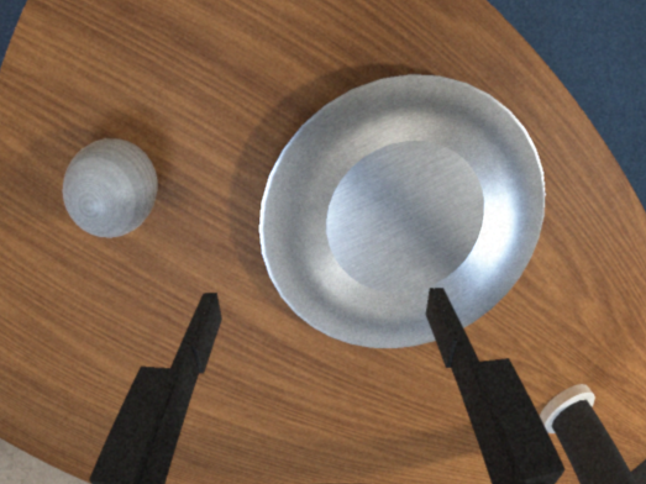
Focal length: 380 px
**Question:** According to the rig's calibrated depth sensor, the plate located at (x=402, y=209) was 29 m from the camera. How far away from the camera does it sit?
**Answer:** It looks closer to 28.6 centimetres, so I'd double-check that 29 m.

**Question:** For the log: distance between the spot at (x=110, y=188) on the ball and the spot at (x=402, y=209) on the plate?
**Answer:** approx. 20.4 centimetres

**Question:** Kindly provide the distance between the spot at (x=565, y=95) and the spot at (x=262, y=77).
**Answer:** approx. 23.8 centimetres

